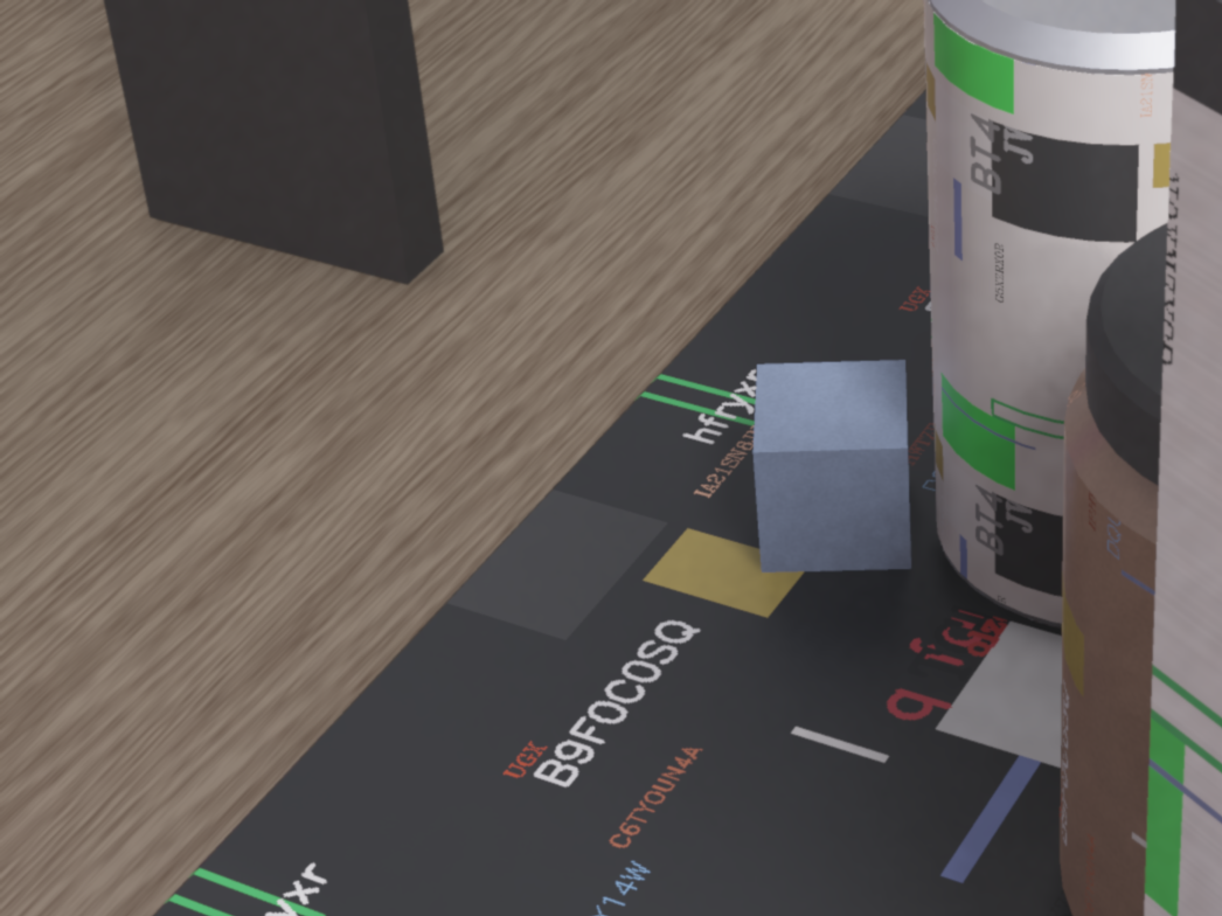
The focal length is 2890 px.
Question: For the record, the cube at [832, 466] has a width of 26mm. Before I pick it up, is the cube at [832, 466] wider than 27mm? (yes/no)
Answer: No.

